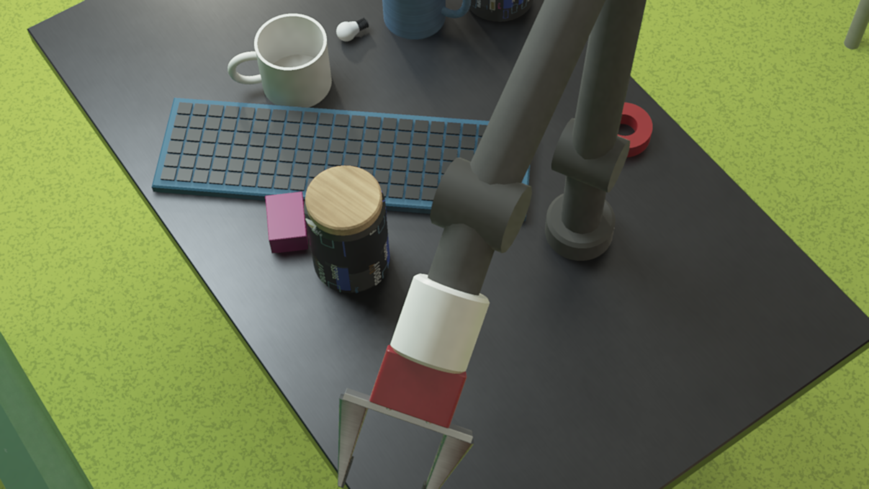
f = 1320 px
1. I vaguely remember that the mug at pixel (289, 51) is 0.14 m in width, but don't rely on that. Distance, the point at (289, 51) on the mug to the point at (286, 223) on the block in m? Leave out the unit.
0.26
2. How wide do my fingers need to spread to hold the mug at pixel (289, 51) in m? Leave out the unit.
0.1
